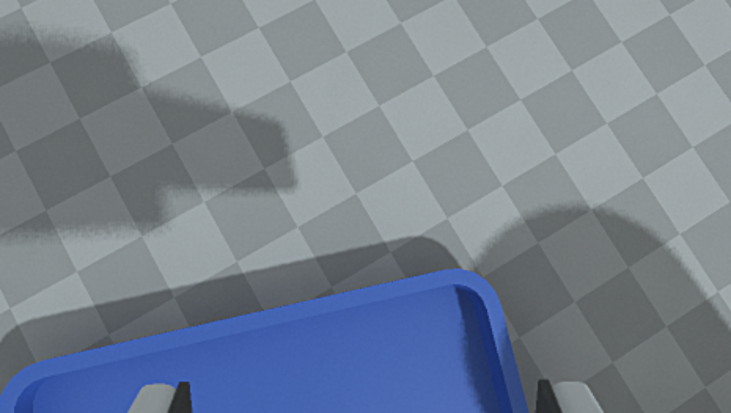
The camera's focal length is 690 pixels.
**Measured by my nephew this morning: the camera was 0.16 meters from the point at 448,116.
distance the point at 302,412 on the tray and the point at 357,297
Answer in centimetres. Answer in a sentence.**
I get 2.7 cm.

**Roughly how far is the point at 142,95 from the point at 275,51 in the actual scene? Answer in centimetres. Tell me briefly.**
Straight line: 3.2 cm.

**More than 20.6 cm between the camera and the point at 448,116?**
no

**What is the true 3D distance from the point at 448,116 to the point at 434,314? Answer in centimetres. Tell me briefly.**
4.5 cm

